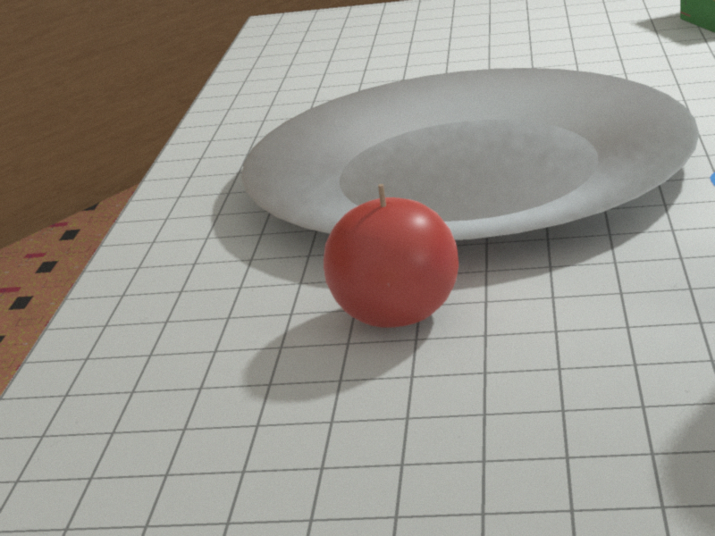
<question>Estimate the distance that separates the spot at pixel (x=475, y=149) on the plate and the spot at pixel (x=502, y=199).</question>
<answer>78 millimetres.</answer>
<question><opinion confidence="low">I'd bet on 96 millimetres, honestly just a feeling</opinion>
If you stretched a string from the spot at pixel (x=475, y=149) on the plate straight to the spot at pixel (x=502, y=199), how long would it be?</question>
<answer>78 millimetres.</answer>
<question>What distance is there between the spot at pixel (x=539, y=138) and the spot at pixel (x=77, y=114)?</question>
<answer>2209 millimetres.</answer>
